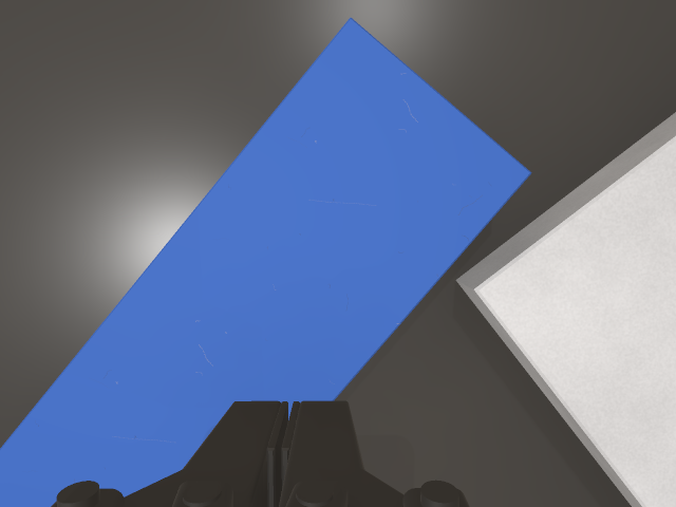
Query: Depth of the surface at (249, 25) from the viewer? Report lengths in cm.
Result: 13.7 centimeters
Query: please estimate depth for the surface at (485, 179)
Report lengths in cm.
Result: 10.9 centimeters
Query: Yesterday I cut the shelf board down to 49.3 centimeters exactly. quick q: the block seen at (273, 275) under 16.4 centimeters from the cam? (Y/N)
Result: Y
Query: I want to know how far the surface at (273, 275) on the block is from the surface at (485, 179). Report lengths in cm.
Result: 5.7 centimeters
